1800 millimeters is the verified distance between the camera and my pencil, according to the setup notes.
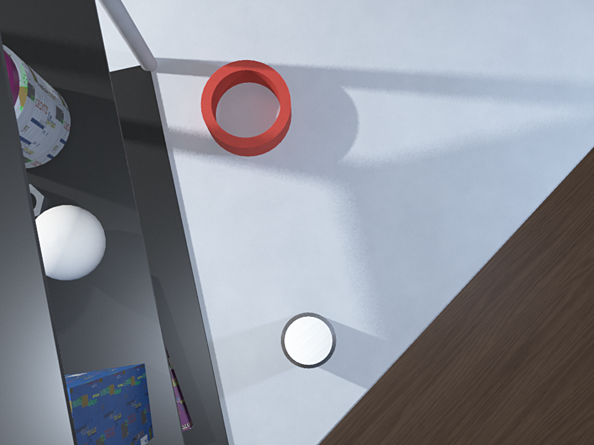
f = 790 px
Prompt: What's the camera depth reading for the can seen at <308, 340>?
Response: Roughly 745 millimeters.

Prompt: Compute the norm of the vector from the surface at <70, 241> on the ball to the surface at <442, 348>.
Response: Roughly 1040 millimeters.

